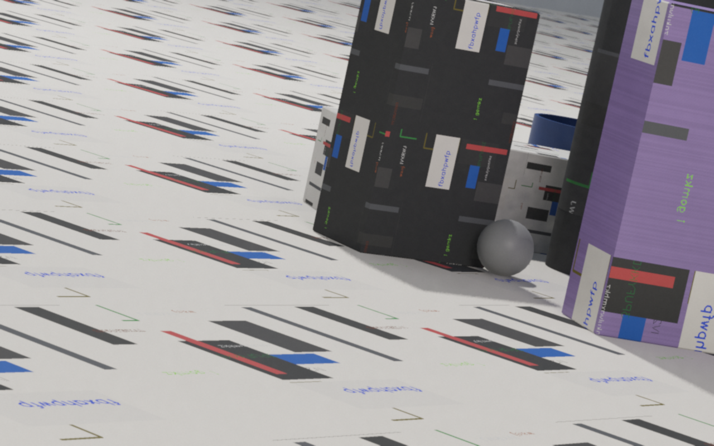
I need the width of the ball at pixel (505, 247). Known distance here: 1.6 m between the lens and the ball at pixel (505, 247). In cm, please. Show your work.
Depth ~ 160.0 cm (from the question)
Edge pixels: (477, 247), (533, 247)
Apparent size = 533 - 477 = 56 px
Focal length ~ 2650 px
Actual size = depth * apparent size / focal length = 160.0 * 56 / 2650 = 3.4 cm
